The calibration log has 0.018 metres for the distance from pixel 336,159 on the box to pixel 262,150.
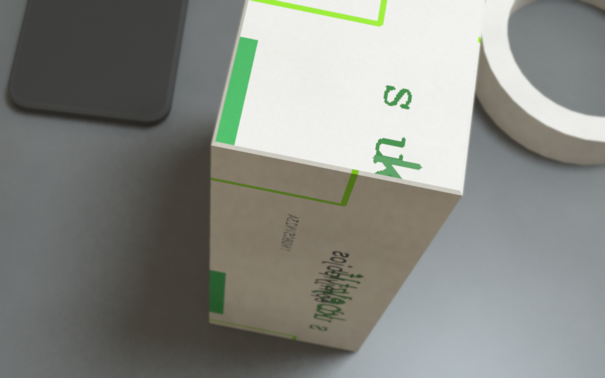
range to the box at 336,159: 0.225 metres
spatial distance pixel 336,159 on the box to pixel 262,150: 0.018 metres
